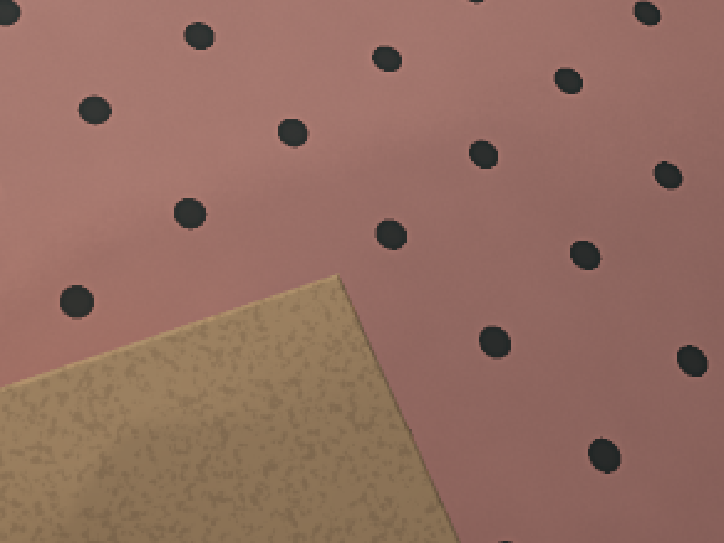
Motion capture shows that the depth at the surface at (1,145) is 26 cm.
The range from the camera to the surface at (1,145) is 26 cm.
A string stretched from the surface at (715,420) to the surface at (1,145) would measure 19 cm.
